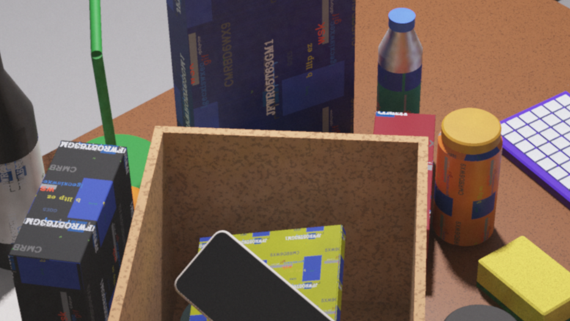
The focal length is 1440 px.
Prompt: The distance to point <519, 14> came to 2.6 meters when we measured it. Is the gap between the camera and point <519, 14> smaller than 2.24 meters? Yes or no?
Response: no

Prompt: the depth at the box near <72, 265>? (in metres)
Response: 1.73 meters

